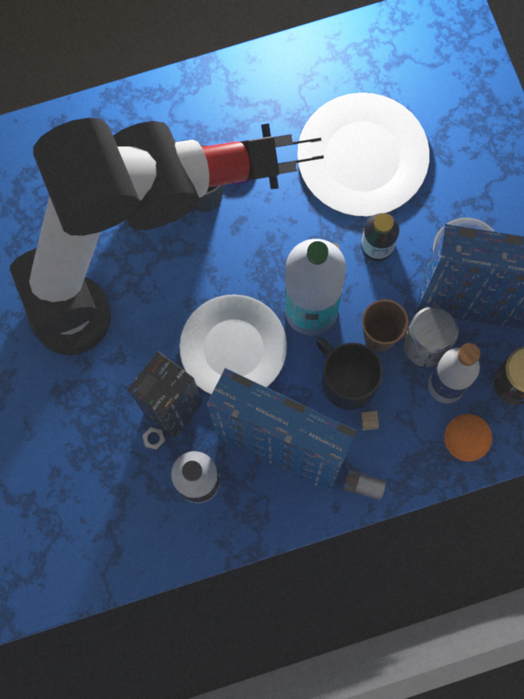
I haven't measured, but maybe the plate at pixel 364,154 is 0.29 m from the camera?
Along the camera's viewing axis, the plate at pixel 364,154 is 1.94 m out.
